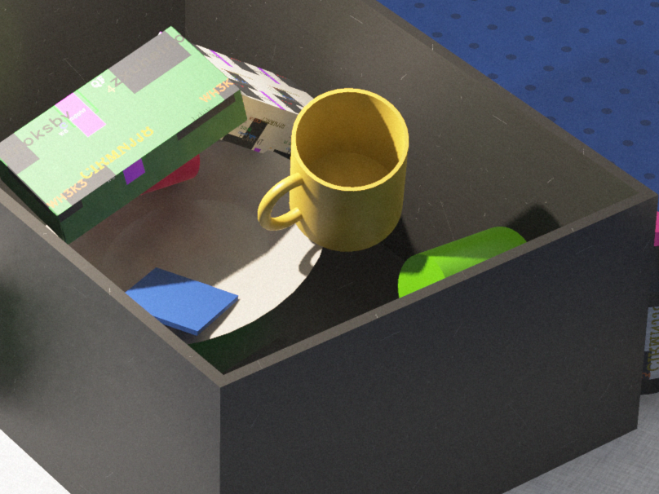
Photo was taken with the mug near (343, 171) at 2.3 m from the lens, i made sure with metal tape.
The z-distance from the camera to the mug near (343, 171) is 2.3 m.
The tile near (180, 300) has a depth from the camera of 2.26 m.
